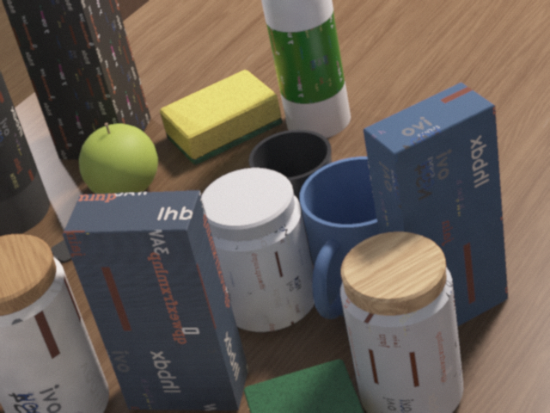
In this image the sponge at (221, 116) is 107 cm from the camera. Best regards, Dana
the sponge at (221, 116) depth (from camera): 107 cm.
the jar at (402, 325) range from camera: 72 cm.
